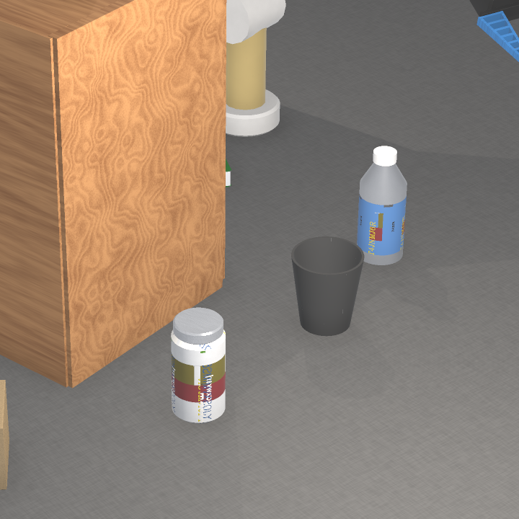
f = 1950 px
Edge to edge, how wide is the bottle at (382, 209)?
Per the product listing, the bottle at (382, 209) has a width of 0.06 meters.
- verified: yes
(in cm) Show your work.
Physical span ≈ 6.0 cm (from the question)
So the width is 6.0 cm.
